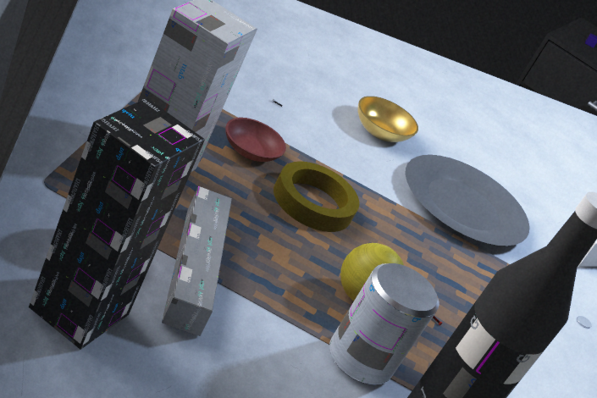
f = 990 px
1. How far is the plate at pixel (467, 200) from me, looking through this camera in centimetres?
In camera coordinates, the plate at pixel (467, 200) has a depth of 139.2 cm.
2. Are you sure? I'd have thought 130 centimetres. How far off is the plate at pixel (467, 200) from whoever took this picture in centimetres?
The depth at the plate at pixel (467, 200) is 139.2 cm.
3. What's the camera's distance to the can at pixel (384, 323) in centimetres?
The can at pixel (384, 323) sits 97.2 cm from the camera.
